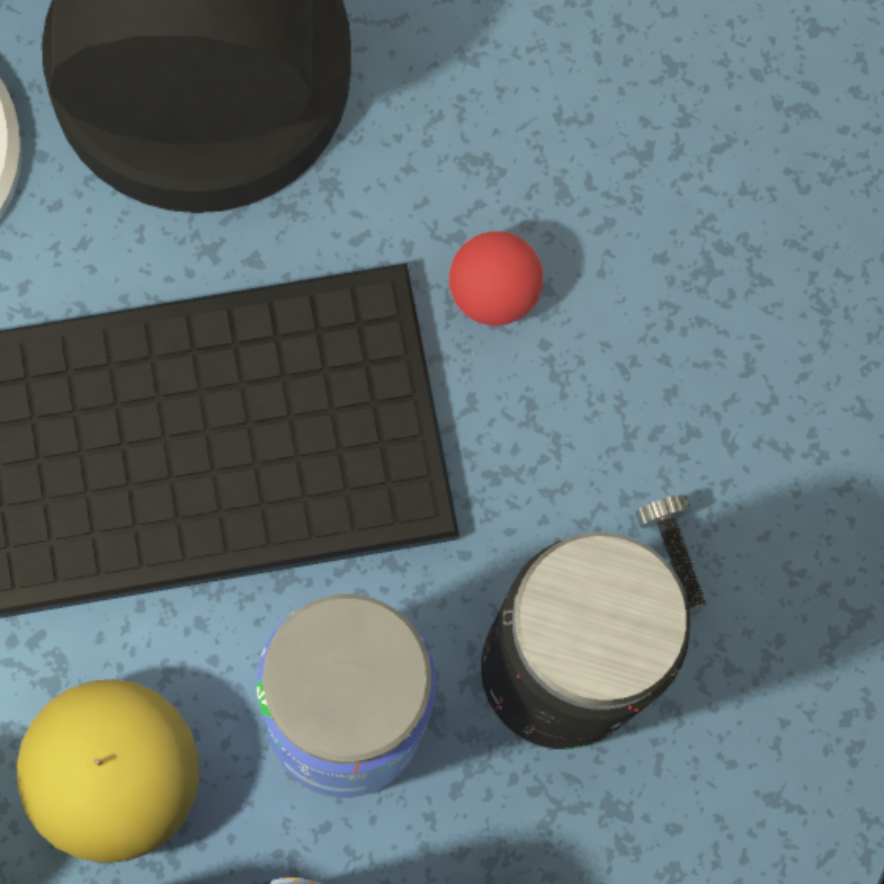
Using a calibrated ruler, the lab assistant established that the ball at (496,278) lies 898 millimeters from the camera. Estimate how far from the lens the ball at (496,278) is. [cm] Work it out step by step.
Depth = 89.8 cm (given)
No estimate is needed, so the answer is 89.8 cm.
